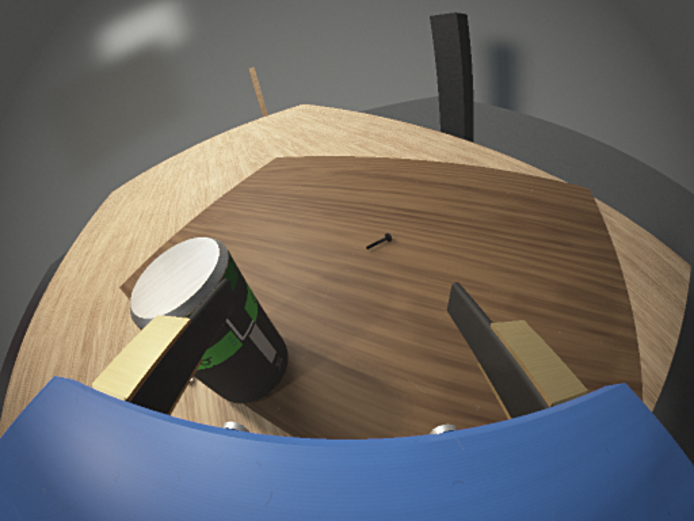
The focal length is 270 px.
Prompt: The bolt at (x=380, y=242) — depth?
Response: Around 11.3 inches.

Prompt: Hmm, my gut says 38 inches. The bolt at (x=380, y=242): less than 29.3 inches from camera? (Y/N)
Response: Y.

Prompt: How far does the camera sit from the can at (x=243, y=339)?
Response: Around 5.9 inches.

